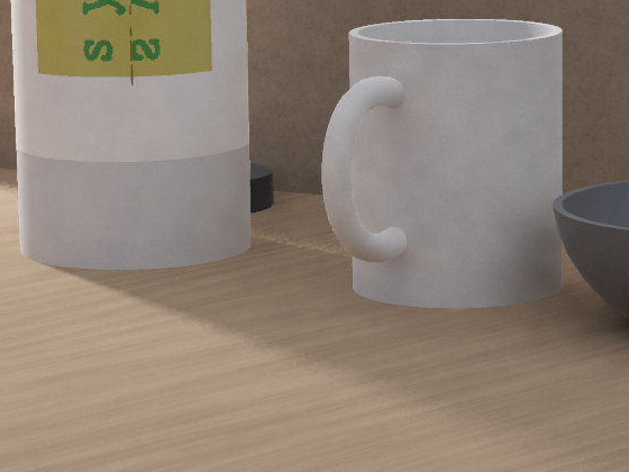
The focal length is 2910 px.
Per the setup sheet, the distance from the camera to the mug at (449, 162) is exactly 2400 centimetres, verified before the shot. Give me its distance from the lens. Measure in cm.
That 2400 centimetres doesn't fit this picture. I'd estimate 98.3 centimetres.
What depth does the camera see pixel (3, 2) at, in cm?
128 centimetres
